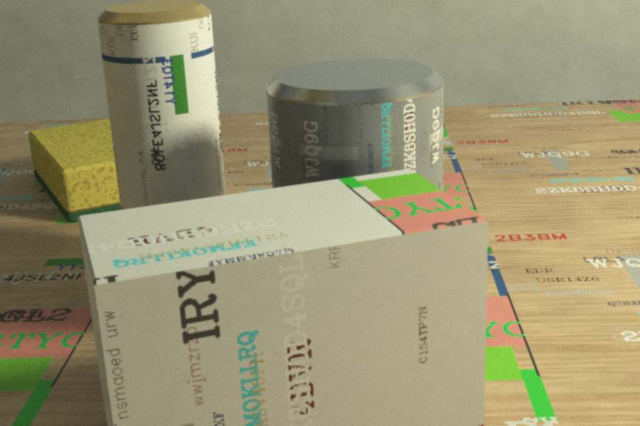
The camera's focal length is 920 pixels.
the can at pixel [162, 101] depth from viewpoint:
42.3cm
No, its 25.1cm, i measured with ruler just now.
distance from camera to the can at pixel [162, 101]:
25.1cm
